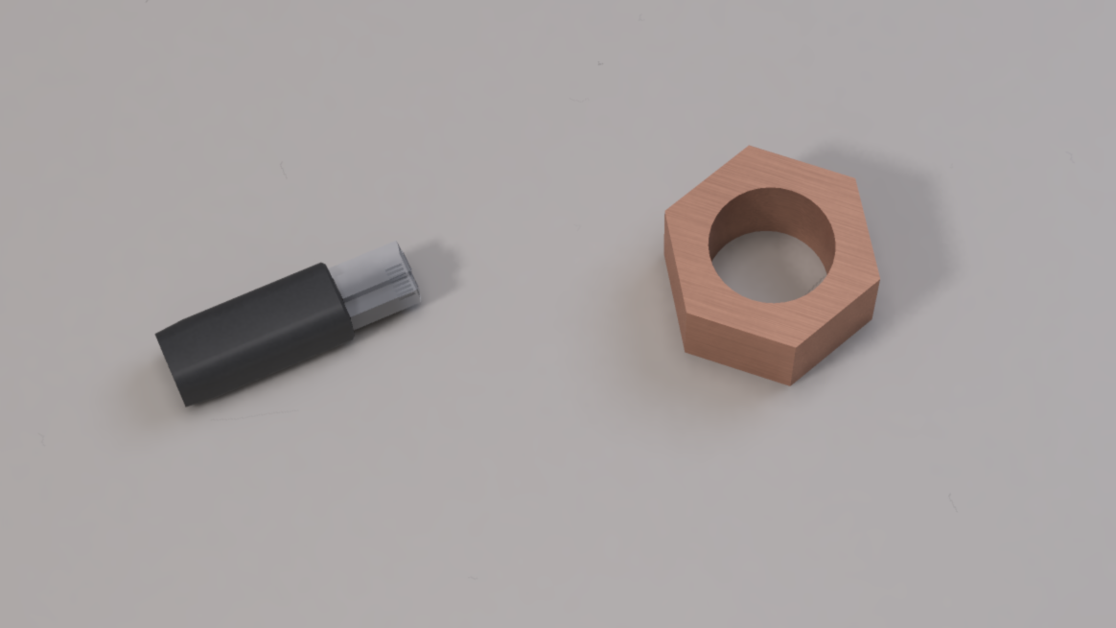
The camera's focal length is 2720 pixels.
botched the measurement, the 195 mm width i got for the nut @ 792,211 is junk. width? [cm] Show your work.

Distance from the camera: about 53.2 cm
Edges: (665, 233), (875, 298)
Span in pixels = sqrt((875 - 665)^2 + (298 - 233)^2) = 220 px
Physical span = distance from the camera * span in pixels / focal length = 53.2 * 220 / 2720 = 4.3 cm
